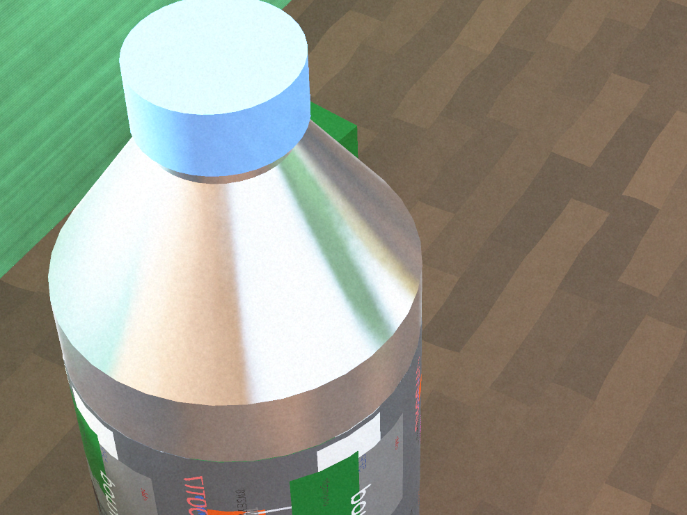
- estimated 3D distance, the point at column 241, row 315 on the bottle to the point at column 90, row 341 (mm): 29
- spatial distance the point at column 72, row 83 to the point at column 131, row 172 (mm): 172
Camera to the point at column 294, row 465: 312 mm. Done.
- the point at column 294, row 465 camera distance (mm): 312
